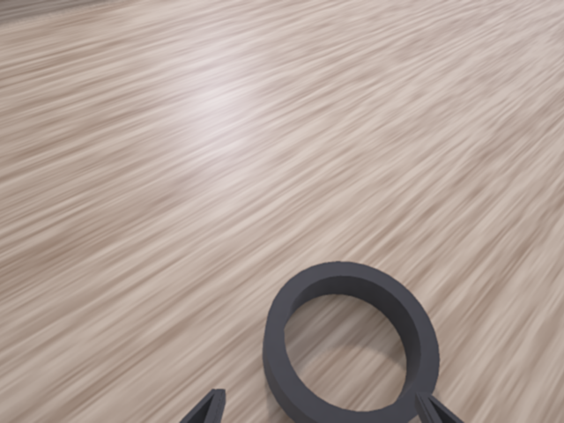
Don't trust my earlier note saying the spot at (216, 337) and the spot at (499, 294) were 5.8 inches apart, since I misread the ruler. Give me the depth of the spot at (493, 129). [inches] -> 15.7 inches.
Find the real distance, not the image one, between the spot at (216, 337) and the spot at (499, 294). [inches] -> 7.6 inches.
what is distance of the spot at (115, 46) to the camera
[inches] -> 16.6 inches.
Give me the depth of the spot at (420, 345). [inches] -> 8.6 inches.
